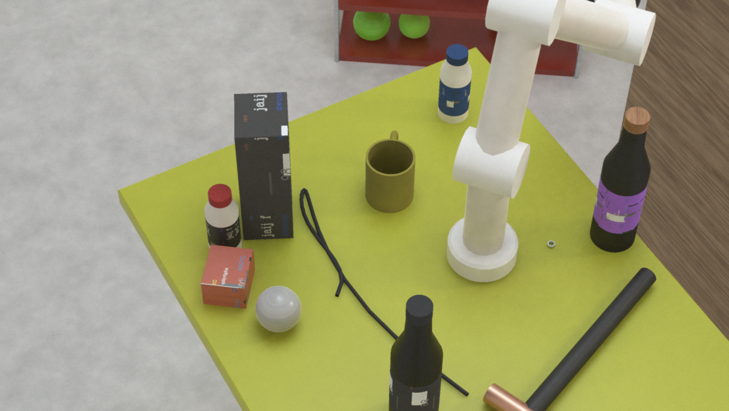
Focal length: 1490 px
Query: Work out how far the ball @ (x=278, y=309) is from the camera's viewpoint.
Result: Approx. 6 ft
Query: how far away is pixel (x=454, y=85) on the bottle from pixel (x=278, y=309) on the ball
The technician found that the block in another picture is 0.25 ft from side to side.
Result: Approx. 1.4 ft
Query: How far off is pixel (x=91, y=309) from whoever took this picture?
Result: Approx. 9.5 ft
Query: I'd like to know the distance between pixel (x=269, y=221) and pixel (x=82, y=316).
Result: Approx. 3.4 ft
